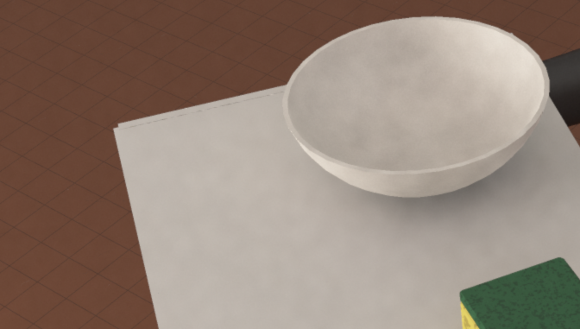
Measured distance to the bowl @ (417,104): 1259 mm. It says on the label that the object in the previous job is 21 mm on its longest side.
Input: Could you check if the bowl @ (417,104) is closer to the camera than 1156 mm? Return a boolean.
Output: False
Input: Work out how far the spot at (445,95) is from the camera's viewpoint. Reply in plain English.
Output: 1256 mm.
